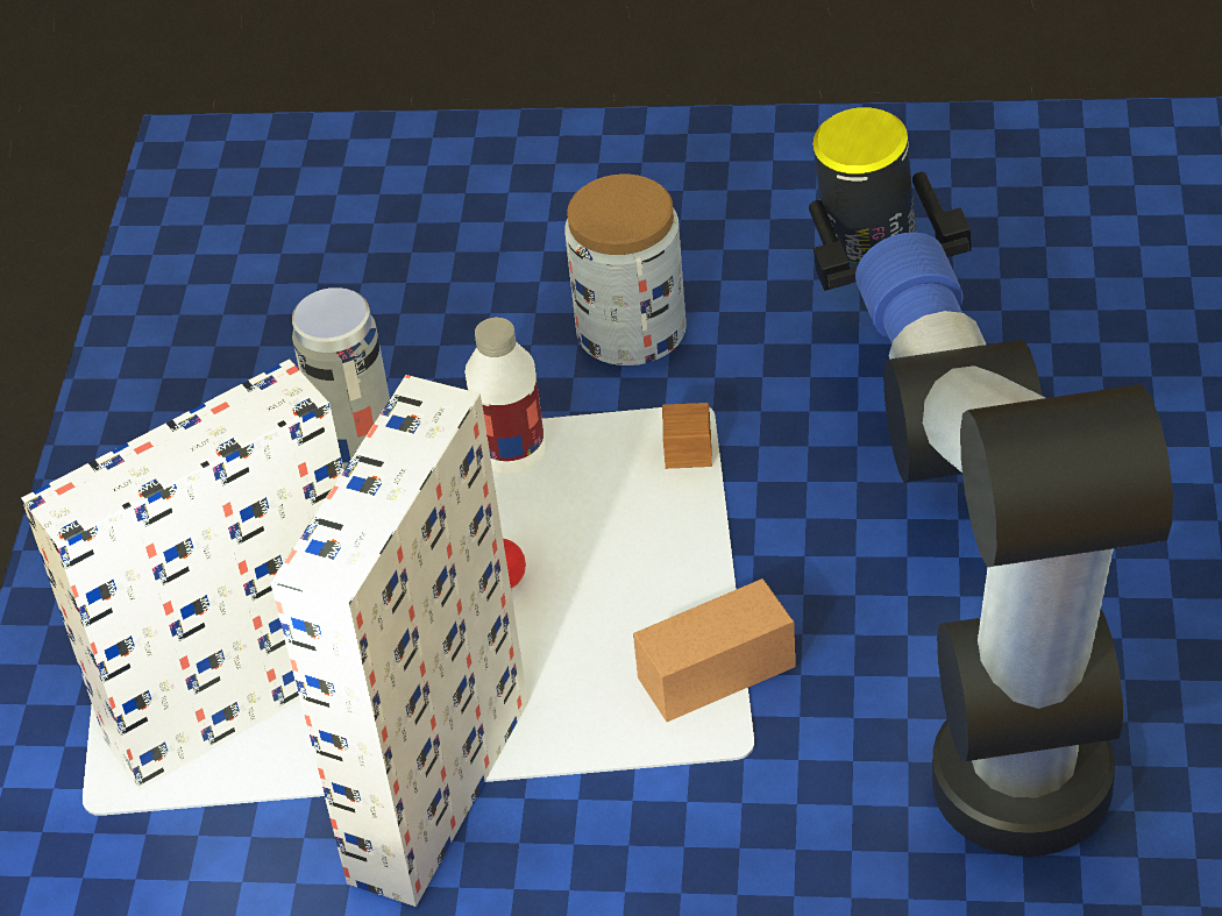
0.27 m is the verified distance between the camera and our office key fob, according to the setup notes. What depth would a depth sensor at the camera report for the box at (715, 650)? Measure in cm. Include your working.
Physical size ≈ 6.7 cm
Edges: (697, 606), (734, 692)
Apparent size = √((734 - 697)² + (692 - 606)²) = 94 px
Focal length ≈ 2670 px
Depth = focal length · physical size / apparent size = 2670 · 6.7 / 94 = 190.3 cm
